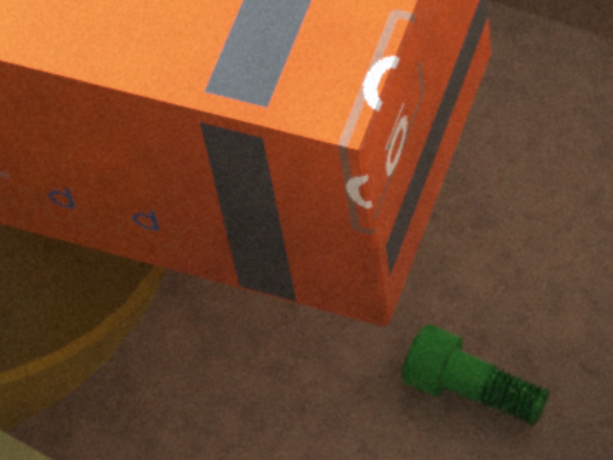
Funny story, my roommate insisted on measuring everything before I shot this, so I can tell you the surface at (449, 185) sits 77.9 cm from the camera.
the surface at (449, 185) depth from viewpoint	77.9 cm
